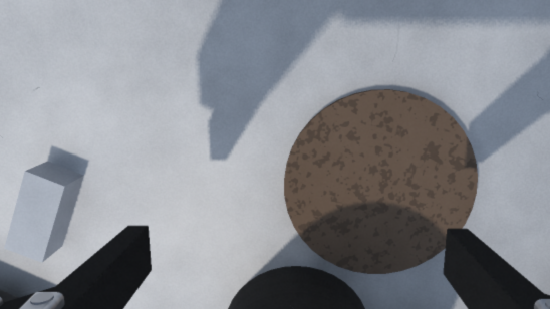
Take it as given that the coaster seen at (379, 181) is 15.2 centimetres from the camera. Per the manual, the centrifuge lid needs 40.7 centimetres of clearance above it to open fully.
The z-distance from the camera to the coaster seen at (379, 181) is 15.2 centimetres.
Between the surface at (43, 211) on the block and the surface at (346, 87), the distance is 11.4 centimetres.
